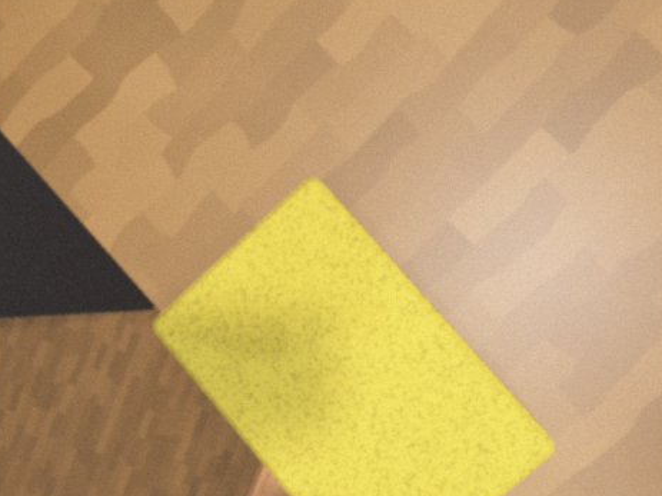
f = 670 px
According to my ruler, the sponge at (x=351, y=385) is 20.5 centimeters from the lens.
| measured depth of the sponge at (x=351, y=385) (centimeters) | 20.5 |
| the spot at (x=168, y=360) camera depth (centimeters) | 100.8 |
